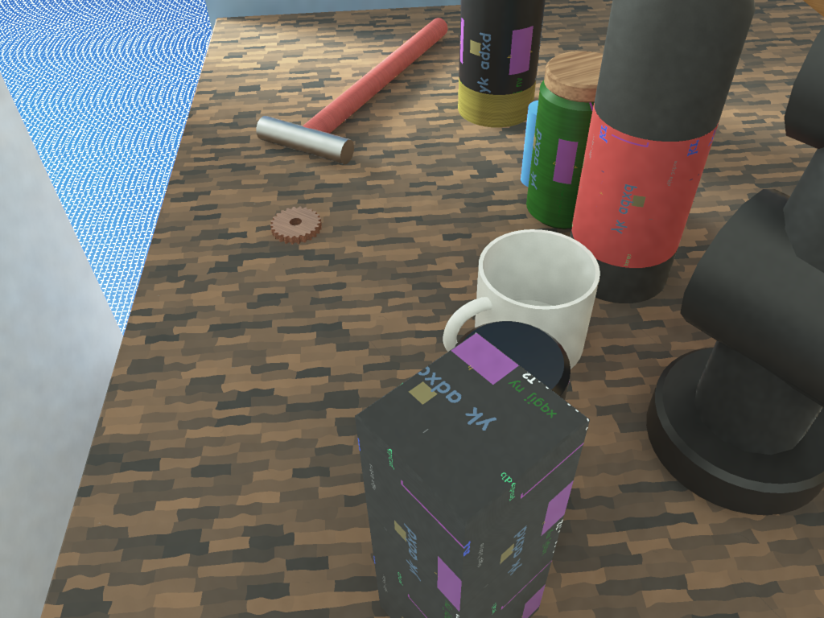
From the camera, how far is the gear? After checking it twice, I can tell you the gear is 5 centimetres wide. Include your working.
True span ≈ 5.0 cm (given)
Edge pixels: (271, 228), (320, 221)
Span in pixels = √((320 - 271)² + (228 - 221)²) = 49 px
Focal length ≈ 690 px
Distance from the camera = focal length · true span / span in pixels = 690 · 5.0 / 49 = 70.4 cm
